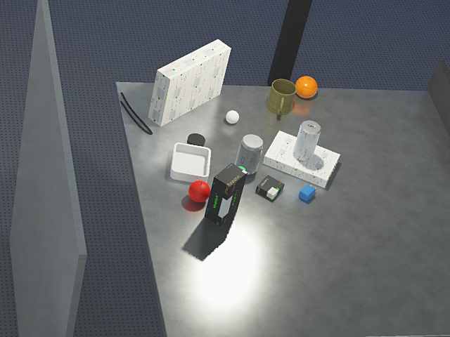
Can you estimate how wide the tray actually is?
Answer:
0.12 meters
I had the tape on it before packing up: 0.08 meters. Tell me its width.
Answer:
0.08 meters
